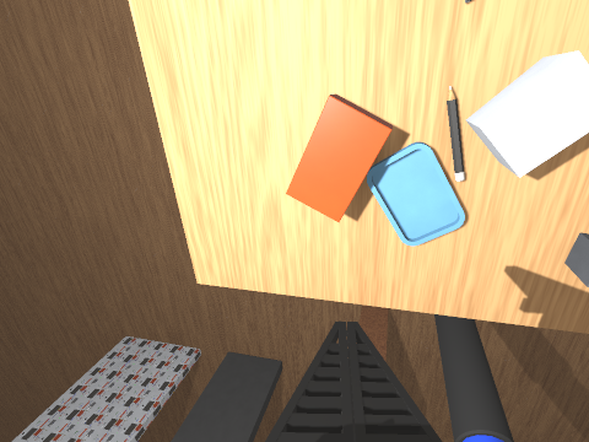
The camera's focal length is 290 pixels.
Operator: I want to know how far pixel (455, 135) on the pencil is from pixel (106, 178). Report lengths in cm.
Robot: 178 centimetres
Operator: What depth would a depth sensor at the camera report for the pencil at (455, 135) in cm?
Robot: 28 centimetres
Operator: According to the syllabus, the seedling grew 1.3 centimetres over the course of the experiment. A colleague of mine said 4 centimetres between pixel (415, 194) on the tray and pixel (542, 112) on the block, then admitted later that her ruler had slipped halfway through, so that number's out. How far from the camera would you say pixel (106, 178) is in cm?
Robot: 166 centimetres
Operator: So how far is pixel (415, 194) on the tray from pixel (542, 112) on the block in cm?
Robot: 14 centimetres
